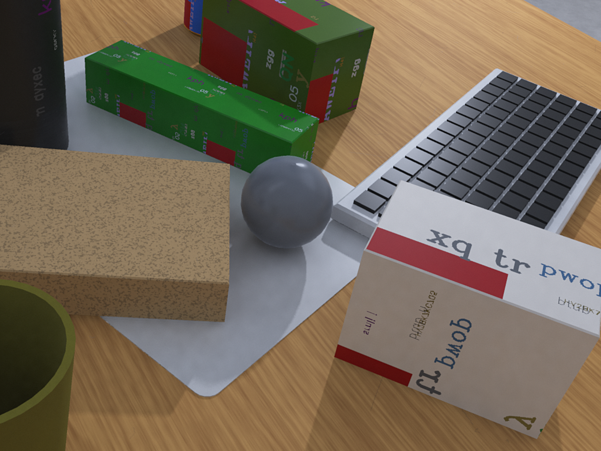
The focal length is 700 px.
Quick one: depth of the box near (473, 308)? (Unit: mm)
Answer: 326
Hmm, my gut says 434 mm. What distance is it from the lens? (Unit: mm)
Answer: 326
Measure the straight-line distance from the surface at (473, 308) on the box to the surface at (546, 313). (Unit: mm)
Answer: 32
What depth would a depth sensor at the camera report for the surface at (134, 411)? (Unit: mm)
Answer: 335
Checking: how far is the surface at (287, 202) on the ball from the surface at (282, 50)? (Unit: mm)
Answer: 179
